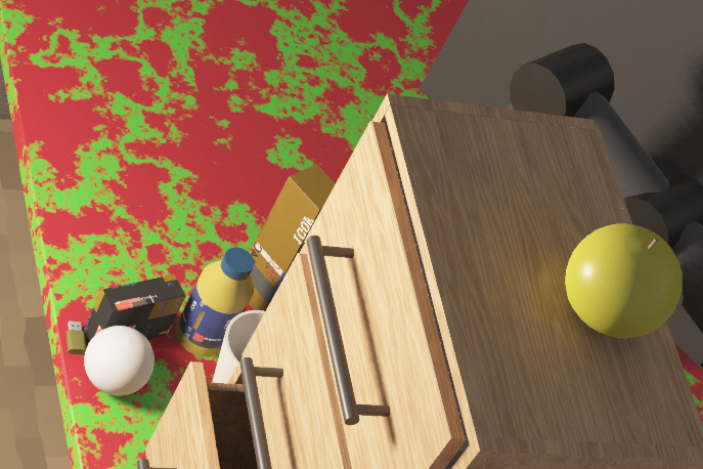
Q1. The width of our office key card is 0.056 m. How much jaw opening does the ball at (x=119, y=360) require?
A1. 0.07 m

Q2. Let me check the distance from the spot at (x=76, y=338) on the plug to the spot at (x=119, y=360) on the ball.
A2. 0.08 m

